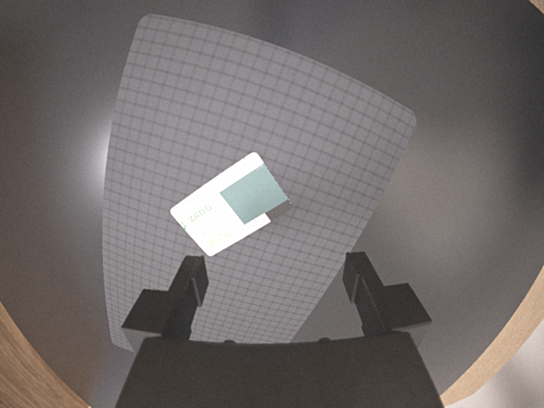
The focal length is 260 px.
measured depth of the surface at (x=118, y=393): 37.5 centimeters
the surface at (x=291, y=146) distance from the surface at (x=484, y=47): 20.7 centimeters
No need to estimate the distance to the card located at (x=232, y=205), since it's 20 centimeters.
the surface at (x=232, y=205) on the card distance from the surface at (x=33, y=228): 24.6 centimeters
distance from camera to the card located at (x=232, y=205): 20 centimeters
